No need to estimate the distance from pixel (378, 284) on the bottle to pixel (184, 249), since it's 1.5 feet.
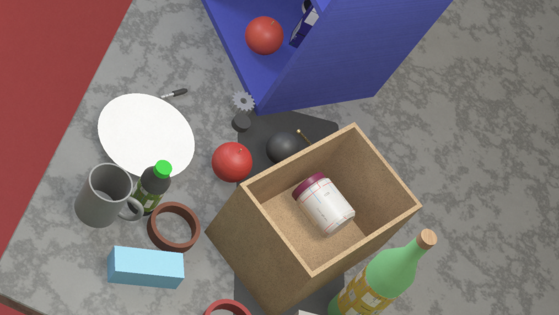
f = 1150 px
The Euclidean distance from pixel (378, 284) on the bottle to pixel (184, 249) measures 1.5 feet.
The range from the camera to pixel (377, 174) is 9.3 feet.
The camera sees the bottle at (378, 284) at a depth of 8.5 feet.
